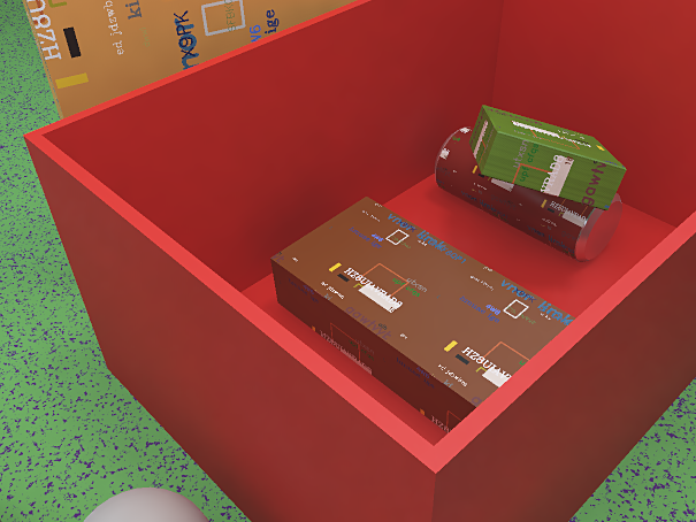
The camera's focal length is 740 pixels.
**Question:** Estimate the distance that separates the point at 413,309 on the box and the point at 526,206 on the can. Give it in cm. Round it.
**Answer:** 14

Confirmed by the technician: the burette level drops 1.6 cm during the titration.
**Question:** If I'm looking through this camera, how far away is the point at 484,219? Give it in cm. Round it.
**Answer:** 56

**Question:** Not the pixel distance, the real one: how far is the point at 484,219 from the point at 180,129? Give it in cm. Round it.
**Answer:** 26

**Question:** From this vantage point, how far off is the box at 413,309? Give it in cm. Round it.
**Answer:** 43

